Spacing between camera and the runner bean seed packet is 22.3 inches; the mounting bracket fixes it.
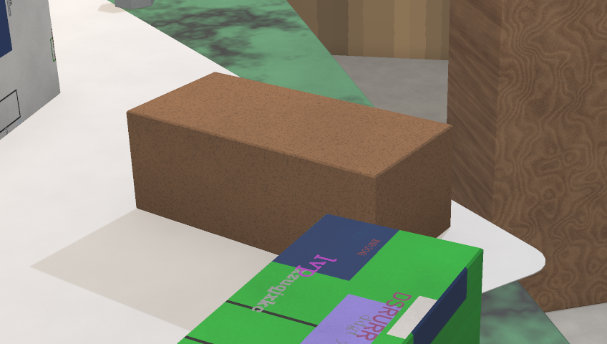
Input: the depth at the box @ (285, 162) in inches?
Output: The distance from the camera to the box @ (285, 162) is 20 inches.
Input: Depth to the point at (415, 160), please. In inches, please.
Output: The distance from the camera to the point at (415, 160) is 20 inches.
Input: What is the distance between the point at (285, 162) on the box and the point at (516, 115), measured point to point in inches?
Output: Measured point to point, the point at (285, 162) on the box and the point at (516, 115) are 54.5 inches apart.
